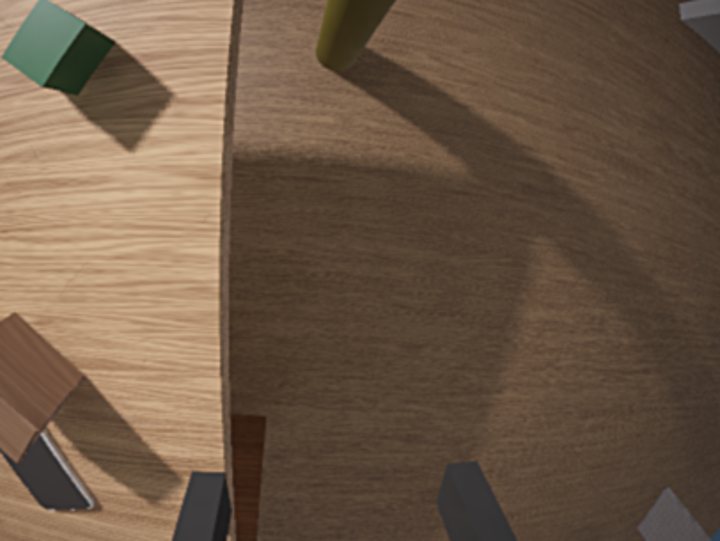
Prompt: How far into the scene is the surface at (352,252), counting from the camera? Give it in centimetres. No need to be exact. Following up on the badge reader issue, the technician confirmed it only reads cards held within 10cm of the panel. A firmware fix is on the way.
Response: 91cm.

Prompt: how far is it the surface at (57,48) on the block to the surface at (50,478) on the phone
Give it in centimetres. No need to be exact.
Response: 34cm.

